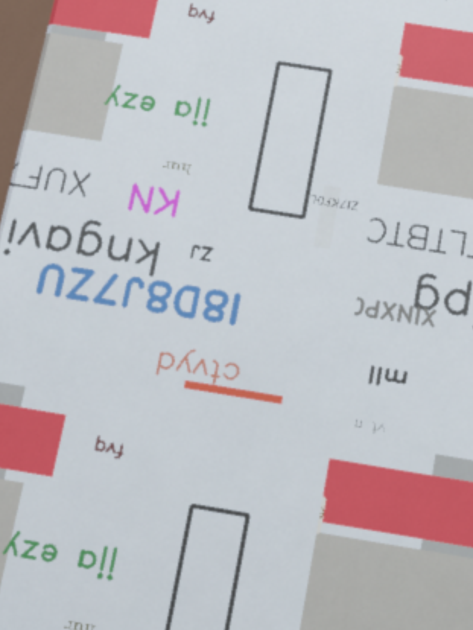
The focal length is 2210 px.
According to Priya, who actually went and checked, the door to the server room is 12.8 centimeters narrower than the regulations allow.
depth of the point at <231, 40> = 35.5 centimeters
